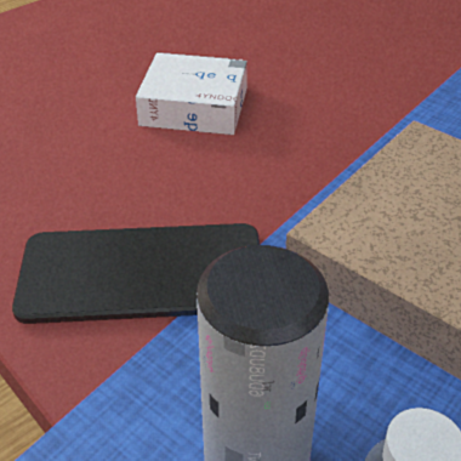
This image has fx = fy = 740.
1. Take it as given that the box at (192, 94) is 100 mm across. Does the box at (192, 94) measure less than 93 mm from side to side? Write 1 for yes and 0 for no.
0
